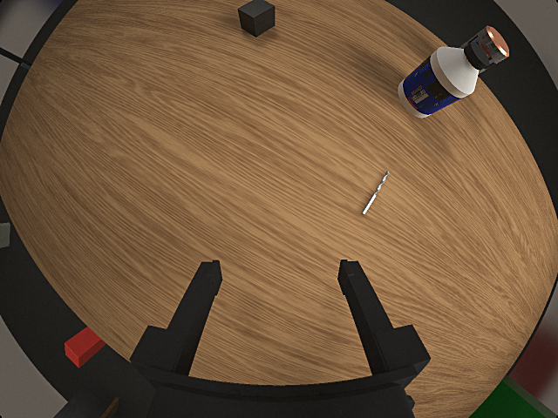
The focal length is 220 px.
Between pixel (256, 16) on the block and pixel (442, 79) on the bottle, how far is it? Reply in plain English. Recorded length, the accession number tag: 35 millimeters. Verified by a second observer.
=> Straight line: 238 millimeters.
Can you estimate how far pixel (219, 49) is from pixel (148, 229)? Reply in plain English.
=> My estimate is 271 millimeters.
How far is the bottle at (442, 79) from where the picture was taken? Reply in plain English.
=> It's roughly 159 millimeters from the lens.
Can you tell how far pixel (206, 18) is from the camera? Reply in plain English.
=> That's 237 millimeters.
